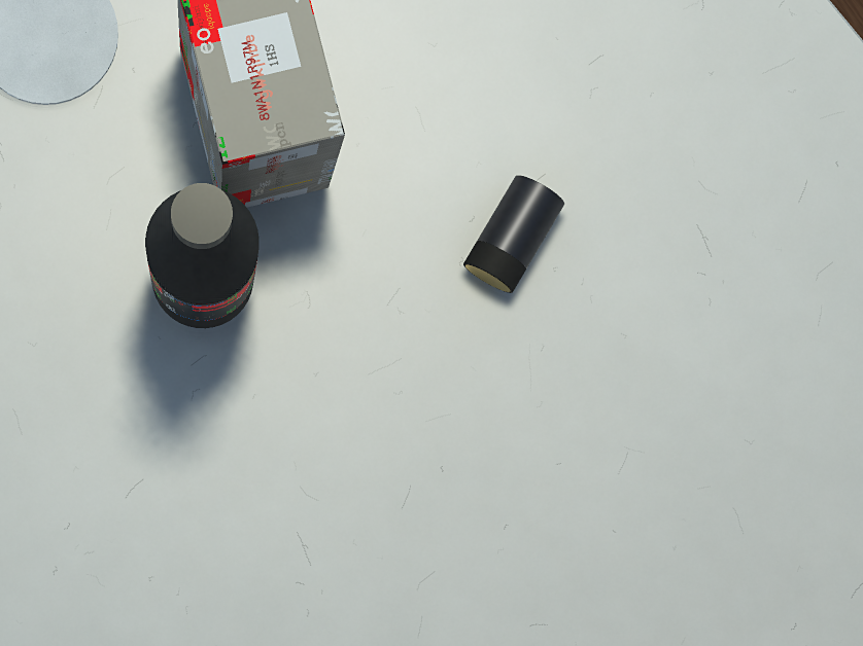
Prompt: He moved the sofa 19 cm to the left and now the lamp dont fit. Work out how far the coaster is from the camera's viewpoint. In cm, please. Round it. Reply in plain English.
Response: 130 cm, roughly.

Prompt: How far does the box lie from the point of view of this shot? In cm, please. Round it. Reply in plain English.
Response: It's about 114 cm away.

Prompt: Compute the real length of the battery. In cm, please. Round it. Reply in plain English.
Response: It's about 6 cm long.

